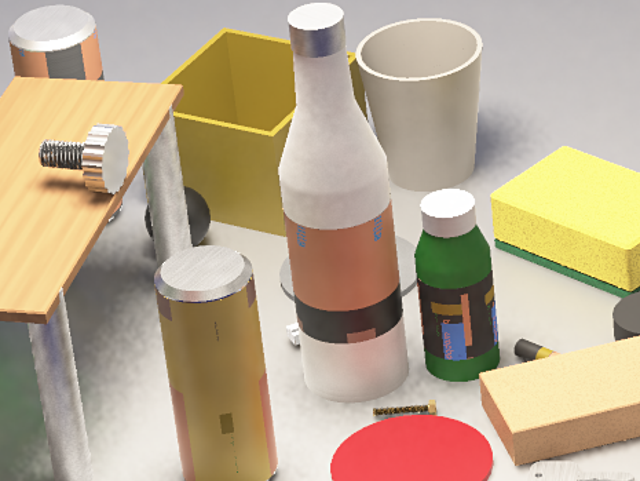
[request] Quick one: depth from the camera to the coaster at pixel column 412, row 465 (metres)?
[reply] Approx. 2.02 meters.
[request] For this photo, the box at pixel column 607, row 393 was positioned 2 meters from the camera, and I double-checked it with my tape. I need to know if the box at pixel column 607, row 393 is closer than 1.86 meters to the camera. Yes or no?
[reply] No.
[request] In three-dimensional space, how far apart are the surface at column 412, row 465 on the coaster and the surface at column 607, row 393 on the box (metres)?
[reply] Approx. 0.11 meters.
